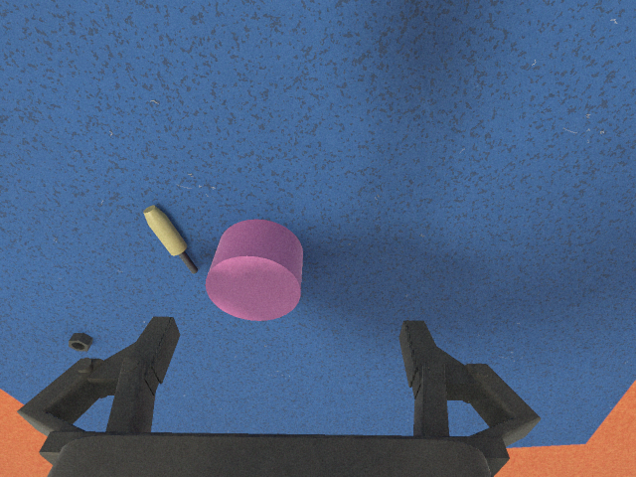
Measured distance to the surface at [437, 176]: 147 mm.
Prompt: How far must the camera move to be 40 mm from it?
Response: 107 mm

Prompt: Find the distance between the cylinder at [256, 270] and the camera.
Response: 148 mm

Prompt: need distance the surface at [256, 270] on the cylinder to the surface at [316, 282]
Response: 49 mm

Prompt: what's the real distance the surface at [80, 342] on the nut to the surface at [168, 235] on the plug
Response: 117 mm

